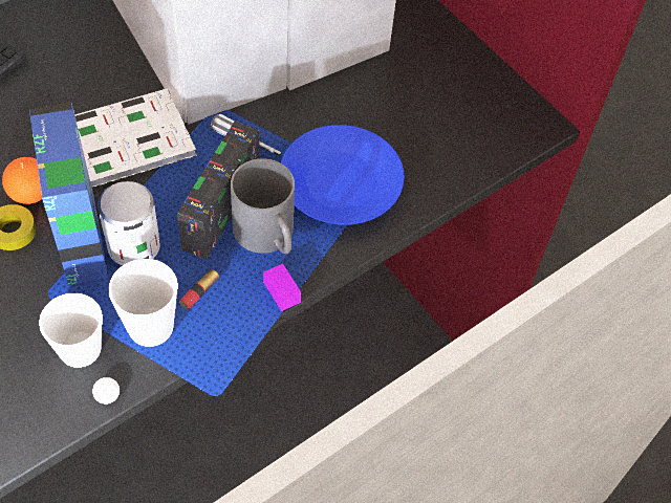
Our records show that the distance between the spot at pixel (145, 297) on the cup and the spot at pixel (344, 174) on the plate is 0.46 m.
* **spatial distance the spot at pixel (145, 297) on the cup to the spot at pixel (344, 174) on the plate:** 0.46 m
